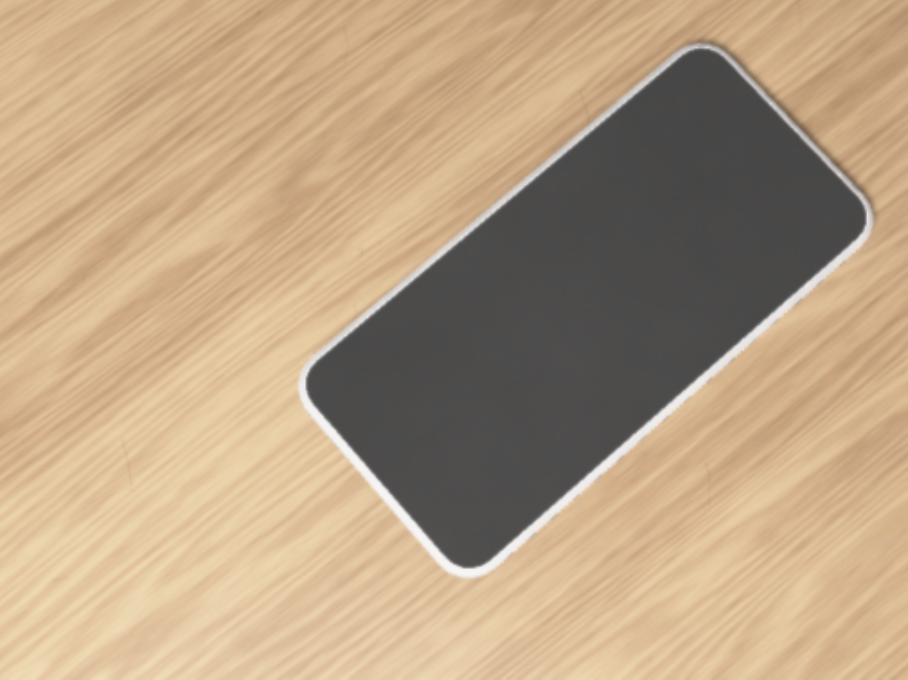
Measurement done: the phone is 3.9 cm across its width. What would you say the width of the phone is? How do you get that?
Actual size = 3.9 cm, as given
Answer: 3.9 cm
